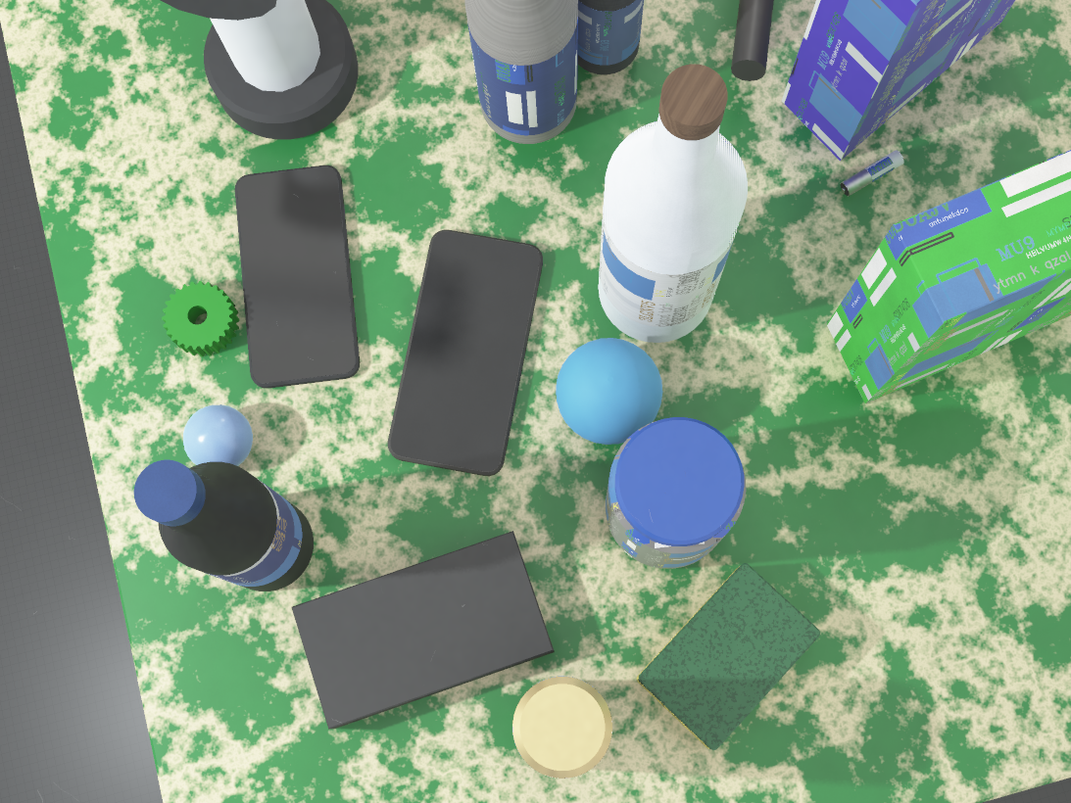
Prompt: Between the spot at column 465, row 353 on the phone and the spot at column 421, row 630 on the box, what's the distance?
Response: 18.1 cm

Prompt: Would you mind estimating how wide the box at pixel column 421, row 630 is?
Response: 7.7 cm

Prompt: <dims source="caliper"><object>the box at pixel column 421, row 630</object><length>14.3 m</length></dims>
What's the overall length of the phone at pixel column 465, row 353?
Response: 15.6 cm

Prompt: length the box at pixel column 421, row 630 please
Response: 14.3 m can't be right. It looks like about 14.3 cm.

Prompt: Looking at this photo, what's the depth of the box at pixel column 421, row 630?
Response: 87 cm

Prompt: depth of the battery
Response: 94.3 cm

